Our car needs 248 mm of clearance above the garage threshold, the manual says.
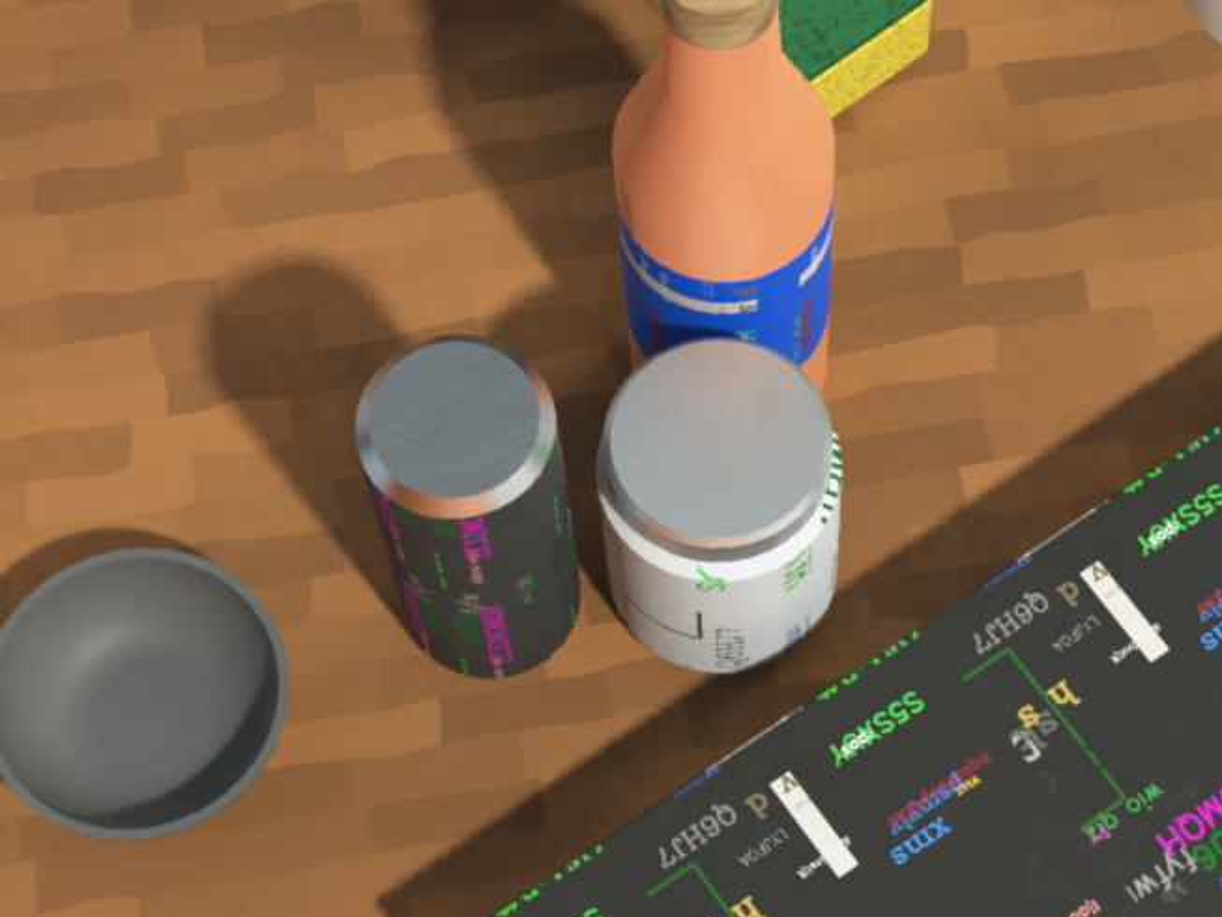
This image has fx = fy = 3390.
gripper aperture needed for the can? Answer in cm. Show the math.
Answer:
Distance from the camera: about 91.0 cm
Edge pixels: (380, 525), (565, 488)
Size in pixels = sqrt((565 - 380)^2 + (525 - 488)^2) = 189 px
Physical size = distance from the camera * size in pixels / focal length = 91.0 * 189 / 3390 = 5.1 cm
